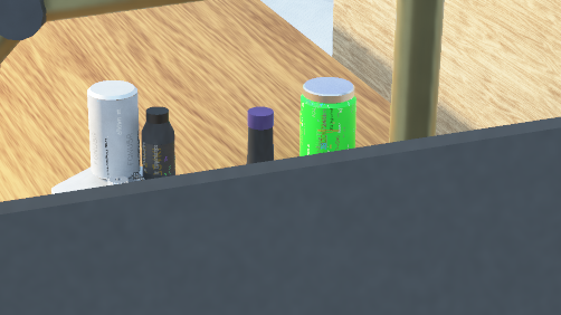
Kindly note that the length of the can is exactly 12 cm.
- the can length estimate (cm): 12
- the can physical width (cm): 6
